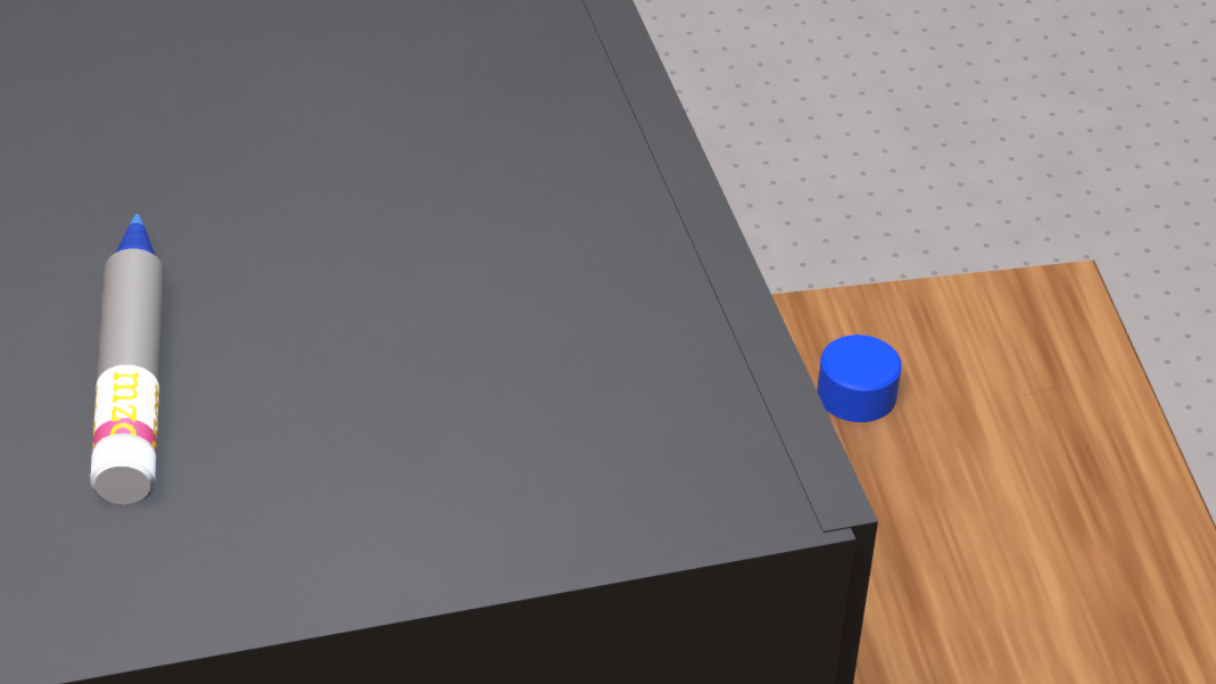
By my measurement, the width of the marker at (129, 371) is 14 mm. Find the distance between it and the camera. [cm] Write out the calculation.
Real size = 1.4 cm (your figure)
Endpoints: (98, 357), (159, 361)
Size in the image = √((159 - 98)² + (361 - 357)²) = 61 px
Focal length ≈ 3190 px
Distance = focal length · real size / size in the image = 3190 · 1.4 / 61 = 73.2 cm
